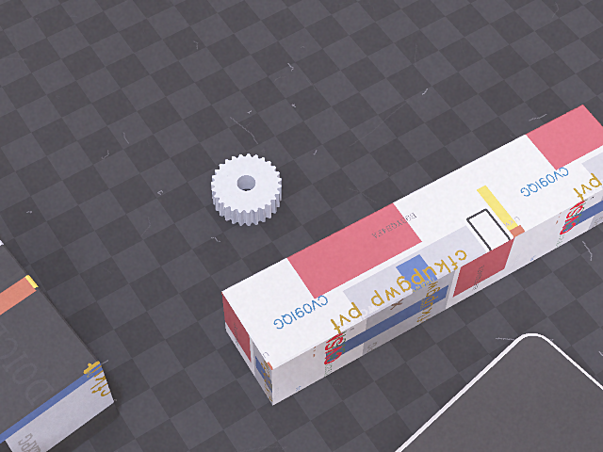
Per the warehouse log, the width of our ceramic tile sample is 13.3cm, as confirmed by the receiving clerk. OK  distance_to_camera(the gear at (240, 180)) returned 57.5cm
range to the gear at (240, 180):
57.5cm.
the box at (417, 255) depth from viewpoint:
51.7cm.
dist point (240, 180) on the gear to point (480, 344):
14.3cm.
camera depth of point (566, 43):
63.4cm.
